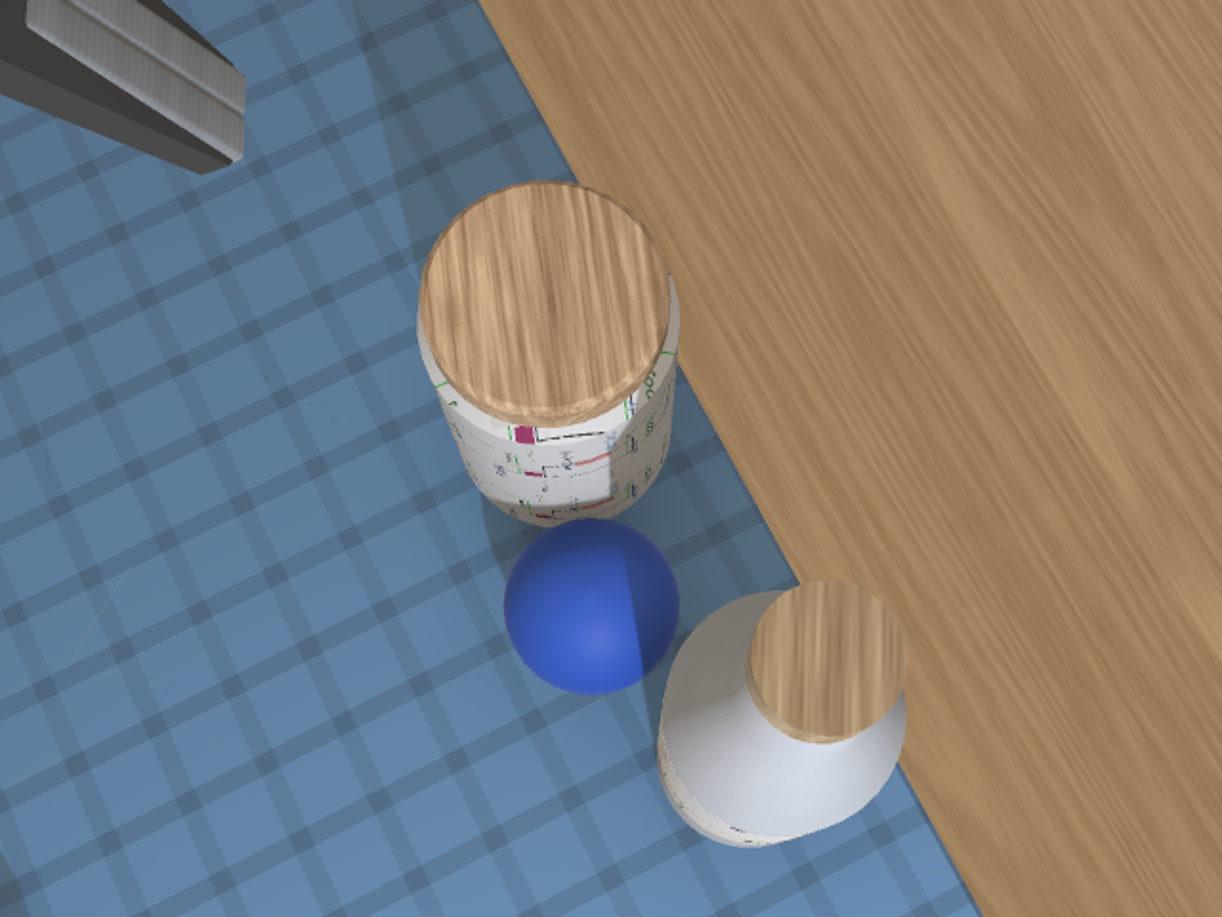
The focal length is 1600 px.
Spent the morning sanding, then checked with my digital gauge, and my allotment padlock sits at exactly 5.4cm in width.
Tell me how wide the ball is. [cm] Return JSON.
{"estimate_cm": 5.4}
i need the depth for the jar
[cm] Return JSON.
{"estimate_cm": 42.8}
